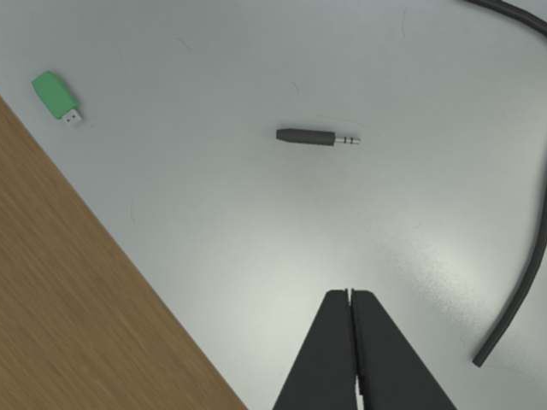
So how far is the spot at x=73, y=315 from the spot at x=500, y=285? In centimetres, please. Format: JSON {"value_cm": 102.4}
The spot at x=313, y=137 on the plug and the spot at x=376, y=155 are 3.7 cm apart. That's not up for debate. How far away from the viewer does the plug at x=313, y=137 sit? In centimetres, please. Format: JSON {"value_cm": 22.8}
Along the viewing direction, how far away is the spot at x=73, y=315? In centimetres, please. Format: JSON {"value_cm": 105.2}
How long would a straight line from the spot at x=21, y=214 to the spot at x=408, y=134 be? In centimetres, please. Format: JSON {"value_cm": 100.2}
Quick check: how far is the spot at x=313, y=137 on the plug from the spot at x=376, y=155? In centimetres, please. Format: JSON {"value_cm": 3.7}
